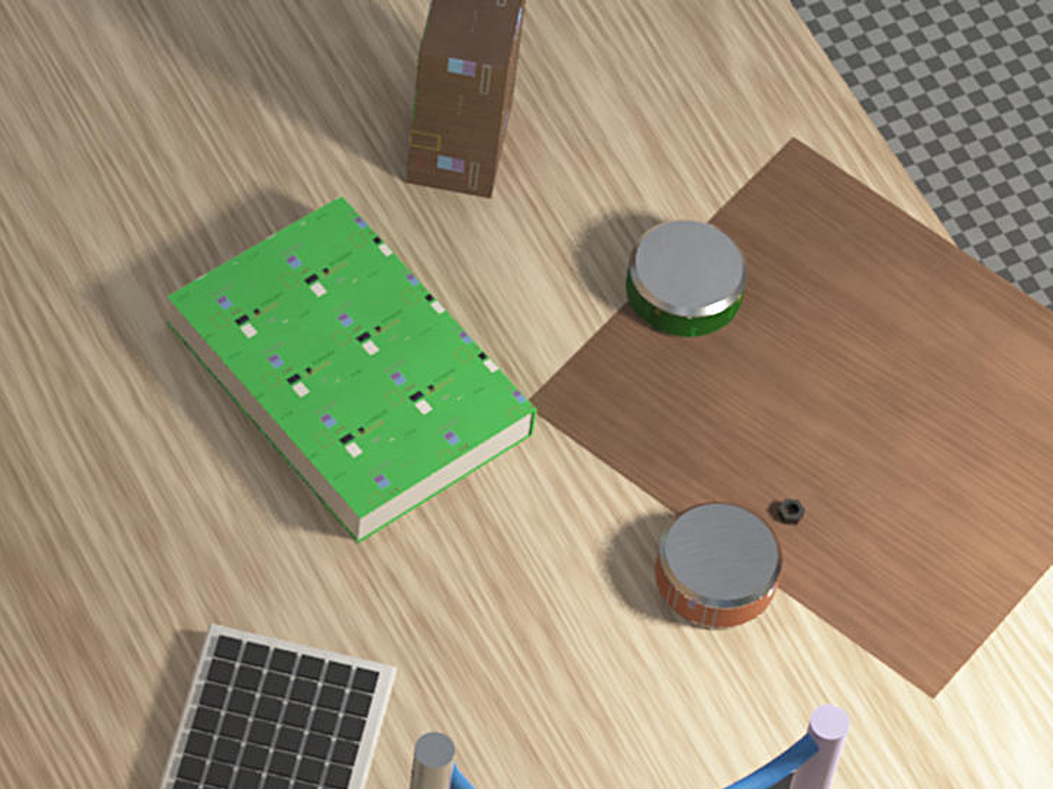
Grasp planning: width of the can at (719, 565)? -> roughly 0.3 feet
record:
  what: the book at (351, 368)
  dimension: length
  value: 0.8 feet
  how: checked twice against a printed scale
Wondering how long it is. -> 0.8 feet
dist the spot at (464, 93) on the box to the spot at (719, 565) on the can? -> roughly 1.4 feet
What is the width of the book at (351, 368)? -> roughly 0.6 feet
